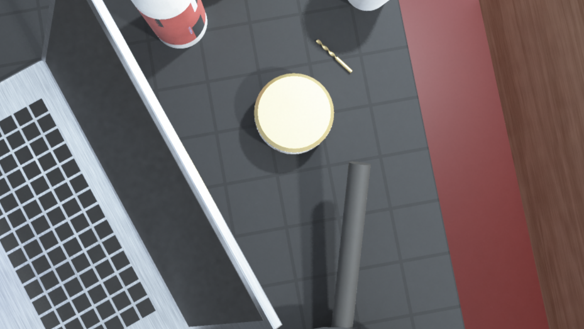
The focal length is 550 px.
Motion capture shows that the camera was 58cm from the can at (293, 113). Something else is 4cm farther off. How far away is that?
That comes to 62cm.
